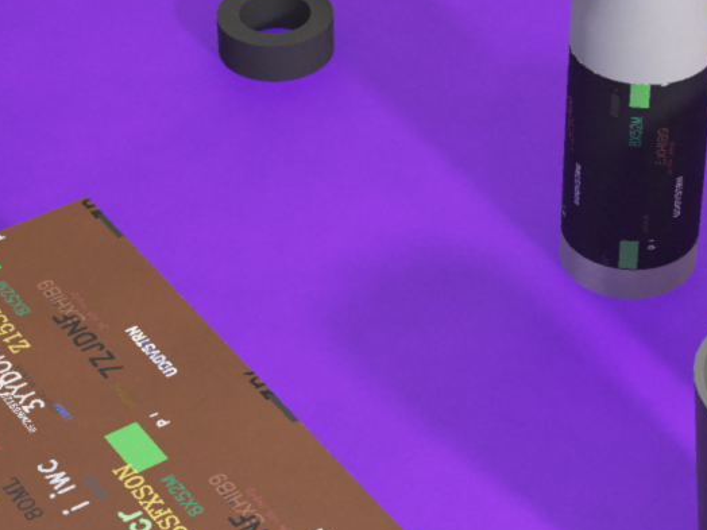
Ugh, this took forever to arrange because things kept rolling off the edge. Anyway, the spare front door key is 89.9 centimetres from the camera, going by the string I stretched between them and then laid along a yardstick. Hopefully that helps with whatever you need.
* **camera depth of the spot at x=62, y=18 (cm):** 109.2
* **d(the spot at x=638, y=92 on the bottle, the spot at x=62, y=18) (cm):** 32.8
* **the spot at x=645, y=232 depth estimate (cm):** 91.2
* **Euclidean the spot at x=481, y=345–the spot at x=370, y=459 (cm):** 7.4
